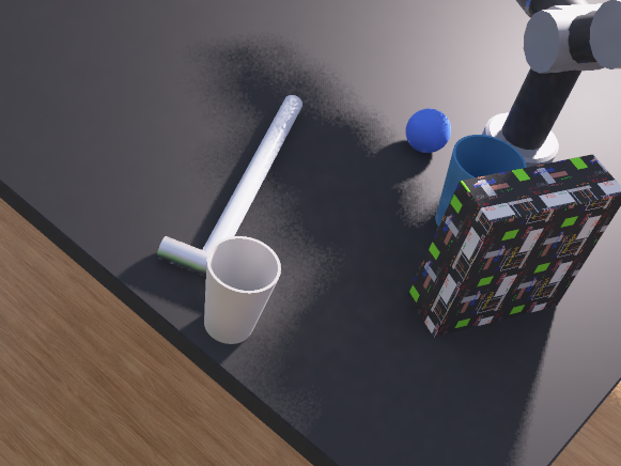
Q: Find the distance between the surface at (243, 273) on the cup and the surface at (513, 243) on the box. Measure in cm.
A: 27.6
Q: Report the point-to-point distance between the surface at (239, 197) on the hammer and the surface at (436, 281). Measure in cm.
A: 24.7
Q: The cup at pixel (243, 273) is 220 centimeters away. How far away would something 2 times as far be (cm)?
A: 440
